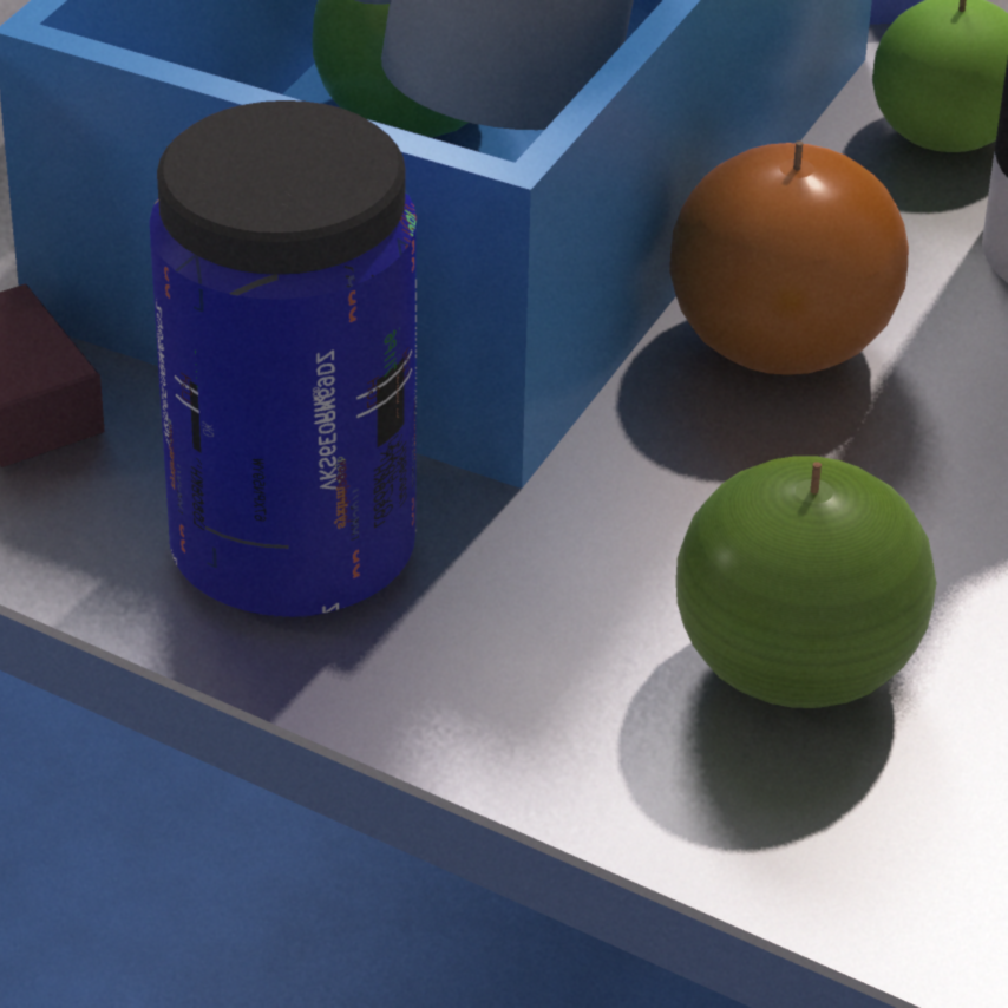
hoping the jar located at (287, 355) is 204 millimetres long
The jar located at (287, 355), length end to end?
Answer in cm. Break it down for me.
Depth ≈ 98.7 cm
Endpoints: (282, 100), (282, 616)
Size in the image = 616 - 100 = 516 px
Focal length ≈ 3190 px
Real size = depth × size in the image / focal length = 98.7 × 516 / 3190 = 16.0 cm
